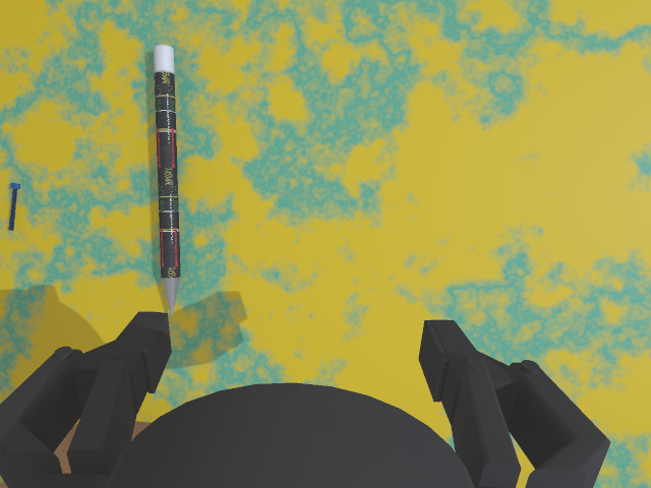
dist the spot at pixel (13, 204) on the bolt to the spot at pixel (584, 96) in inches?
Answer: Approximately 12.4 inches.
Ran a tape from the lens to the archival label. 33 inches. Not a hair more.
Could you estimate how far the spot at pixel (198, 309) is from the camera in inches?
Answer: Approximately 10.3 inches.
